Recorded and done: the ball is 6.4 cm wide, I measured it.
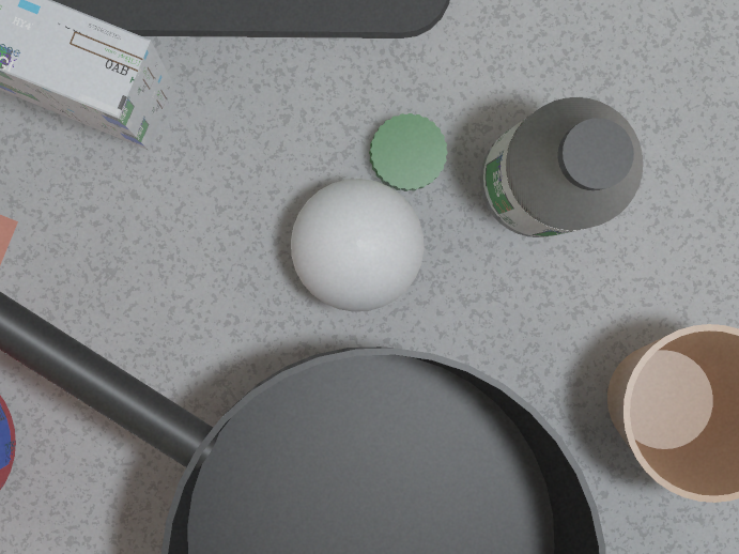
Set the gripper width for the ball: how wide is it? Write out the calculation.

Real span = 6.4 cm (as stated)
Answer: 6.4 cm
